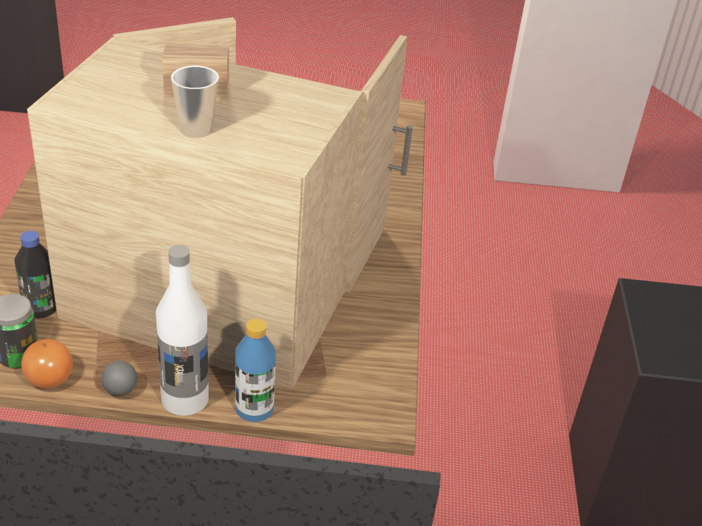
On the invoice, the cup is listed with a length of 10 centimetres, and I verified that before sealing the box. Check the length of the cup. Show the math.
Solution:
Real size = 10.0 cm (given)
There's nothing to calculate: the length is 10.0 cm.
